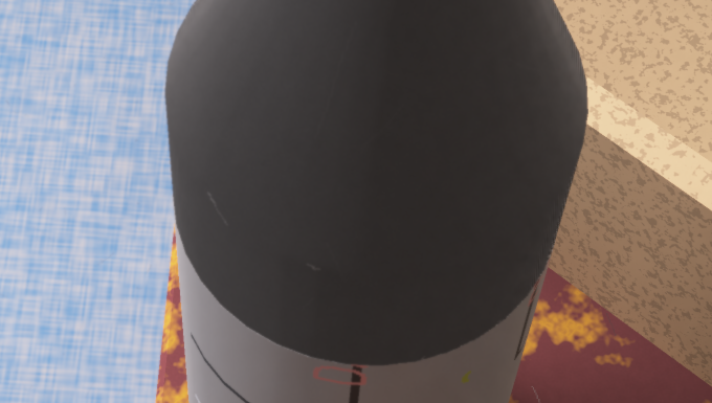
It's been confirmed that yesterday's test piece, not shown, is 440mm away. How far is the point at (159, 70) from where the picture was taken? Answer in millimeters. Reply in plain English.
Around 1547mm.
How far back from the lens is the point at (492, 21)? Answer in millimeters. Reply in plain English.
285mm.
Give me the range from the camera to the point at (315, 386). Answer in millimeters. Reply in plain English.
Depth: 347mm.
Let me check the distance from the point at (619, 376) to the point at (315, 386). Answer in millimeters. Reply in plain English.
That's roughly 177mm.
